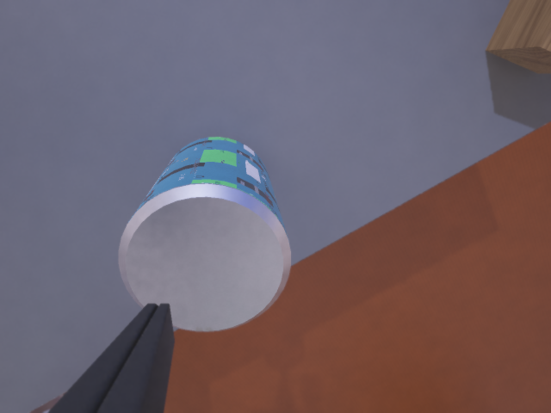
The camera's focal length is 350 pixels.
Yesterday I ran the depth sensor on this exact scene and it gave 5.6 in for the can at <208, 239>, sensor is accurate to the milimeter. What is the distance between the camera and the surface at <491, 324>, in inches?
45.9
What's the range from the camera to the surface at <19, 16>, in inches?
7.8
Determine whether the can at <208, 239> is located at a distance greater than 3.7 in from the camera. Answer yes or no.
yes
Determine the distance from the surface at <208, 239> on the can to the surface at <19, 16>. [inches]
7.1
